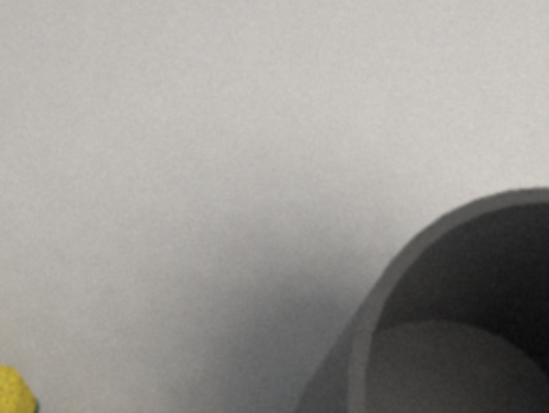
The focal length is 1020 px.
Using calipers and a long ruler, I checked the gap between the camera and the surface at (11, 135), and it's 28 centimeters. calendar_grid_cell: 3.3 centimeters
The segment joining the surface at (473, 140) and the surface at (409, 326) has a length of 6 centimeters.
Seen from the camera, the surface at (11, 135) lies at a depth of 28 centimeters.
